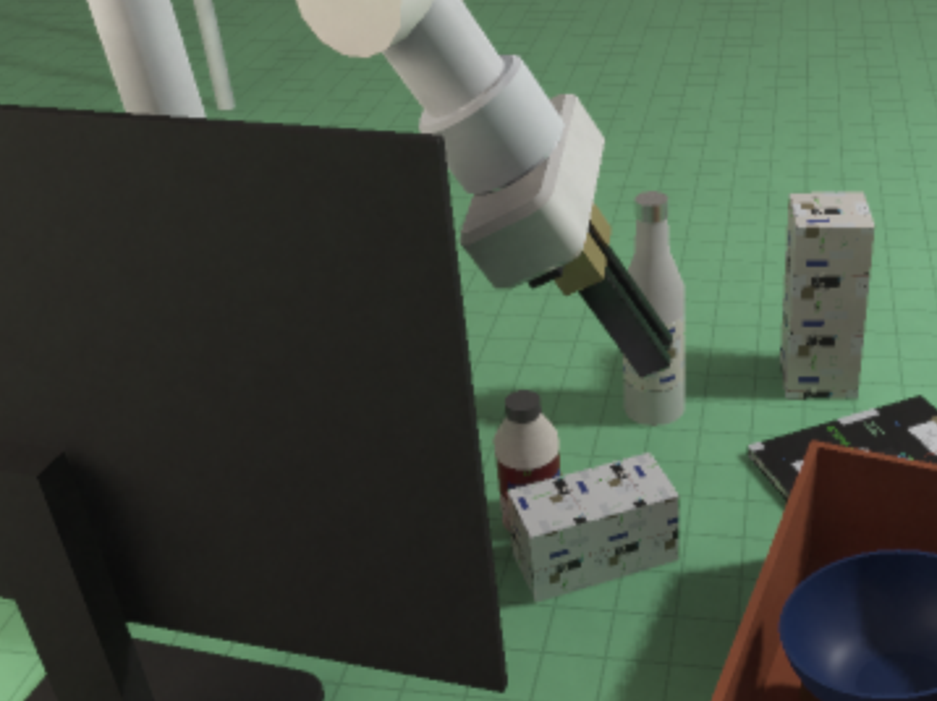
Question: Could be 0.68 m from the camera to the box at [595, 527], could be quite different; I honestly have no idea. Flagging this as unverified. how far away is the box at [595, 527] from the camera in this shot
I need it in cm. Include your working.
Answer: Physical span ≈ 9.0 cm
Endpoints: (582, 473), (611, 579)
Span in the image = √((611 − 582)² + (579 − 473)²) = 110 px
Focal length ≈ 1170 px
Distance = focal length × physical span / span in the image = 1170 × 9.0 / 110 = 95.7 cm
